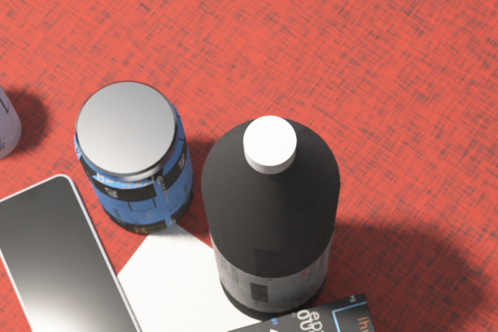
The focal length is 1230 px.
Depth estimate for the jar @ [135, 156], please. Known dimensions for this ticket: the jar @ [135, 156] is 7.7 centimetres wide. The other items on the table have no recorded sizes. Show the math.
Actual size: about 7.7 cm (given)
Edges: (88, 179), (184, 133)
Size in pixels = sqrt((184 - 88)^2 + (179 - 133)^2) = 106 px
Distance from the camera = focal length * actual size / size in pixels = 1230 * 7.7 / 106 = 89.3 cm
